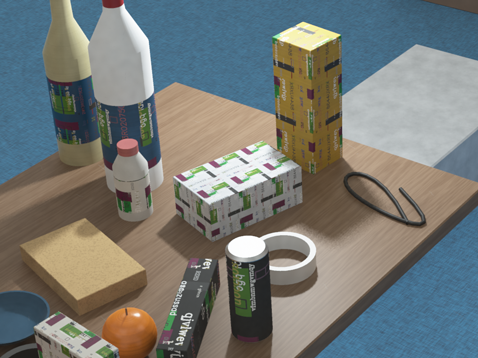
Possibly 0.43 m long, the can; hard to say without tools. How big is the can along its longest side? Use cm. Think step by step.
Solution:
Distance from the camera ≈ 143.7 cm
Opposite edges: (246, 236), (252, 343)
Size in pixels = √((252 − 246)² + (343 − 236)²) = 107 px
Focal length ≈ 1160 px
True size = distance from the camera × size in pixels / focal length = 143.7 × 107 / 1160 = 13.3 cm
